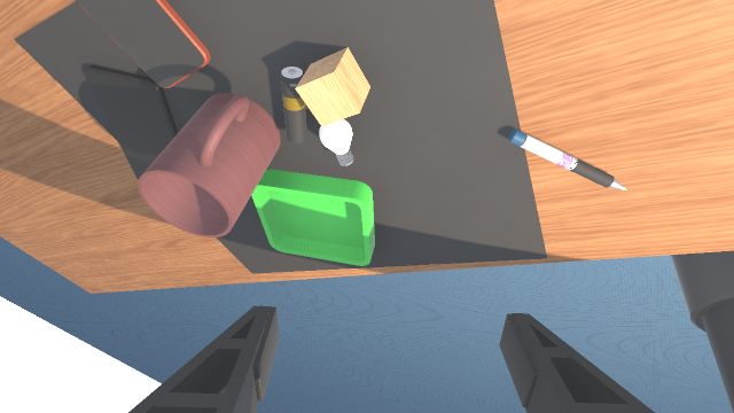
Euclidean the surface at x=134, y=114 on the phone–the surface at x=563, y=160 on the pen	39 cm
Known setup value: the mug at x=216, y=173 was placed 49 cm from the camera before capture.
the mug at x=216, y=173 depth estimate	49 cm
